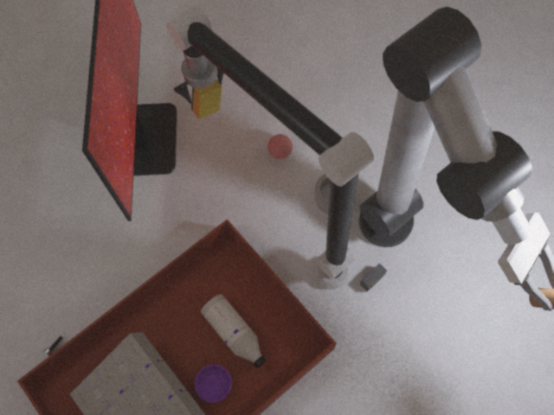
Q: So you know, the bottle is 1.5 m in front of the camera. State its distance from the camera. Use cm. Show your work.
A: Depth = 150.0 cm (as stated)
So the depth is 150.0 cm.
